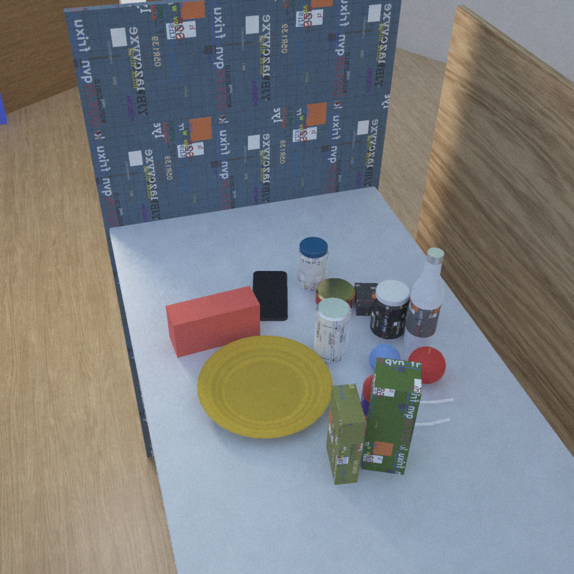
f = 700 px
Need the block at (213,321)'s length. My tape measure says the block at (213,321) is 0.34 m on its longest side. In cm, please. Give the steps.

Real size: about 34.0 cm (as stated)
So the length is 34.0 cm.
